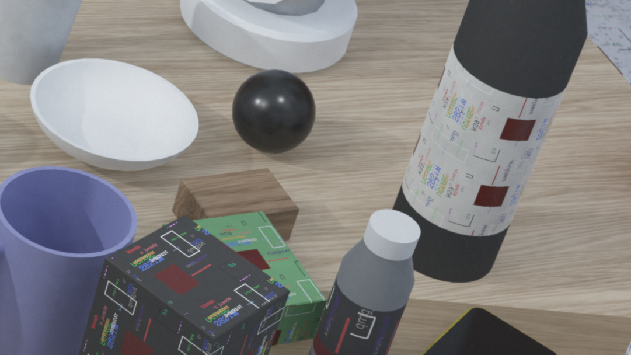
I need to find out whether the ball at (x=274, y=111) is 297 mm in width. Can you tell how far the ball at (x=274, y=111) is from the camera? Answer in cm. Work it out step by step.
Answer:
Actual size ~ 5.6 cm
Endpoints: (232, 111), (315, 111)
Size in the image = 315 - 232 = 83 px
Focal length ~ 1990 px
Depth = focal length * actual size / size in the image = 1990 * 5.6 / 83 = 134.3 cm
